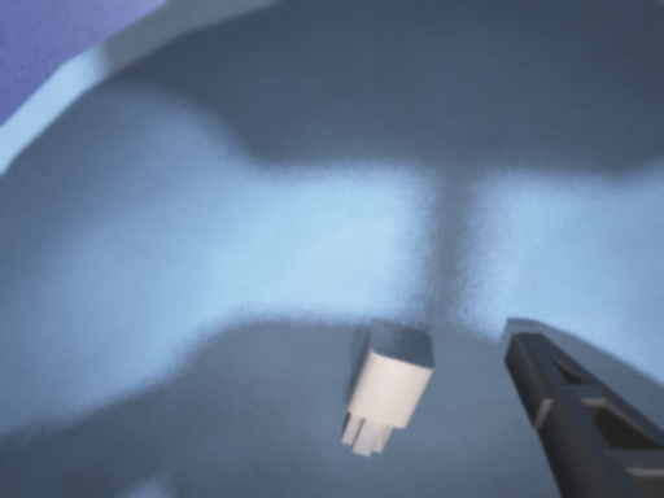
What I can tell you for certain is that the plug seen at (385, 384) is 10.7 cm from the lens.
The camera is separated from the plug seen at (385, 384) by 10.7 cm.
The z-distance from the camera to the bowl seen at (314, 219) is 10.4 cm.
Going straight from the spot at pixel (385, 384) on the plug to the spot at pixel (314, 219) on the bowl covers 4.2 cm.
